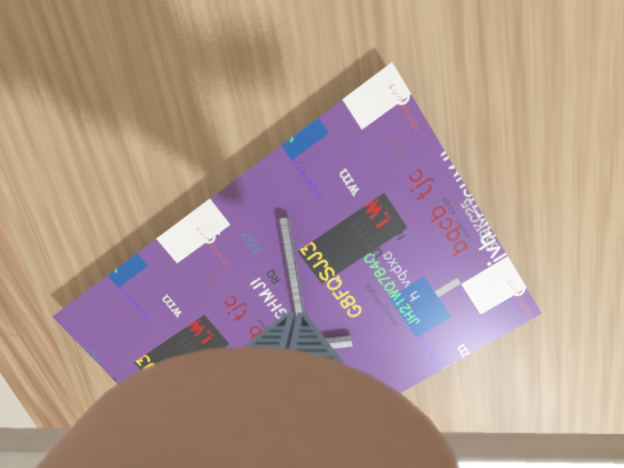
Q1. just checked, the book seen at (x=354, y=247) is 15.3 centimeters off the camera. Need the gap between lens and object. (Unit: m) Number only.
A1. 0.153

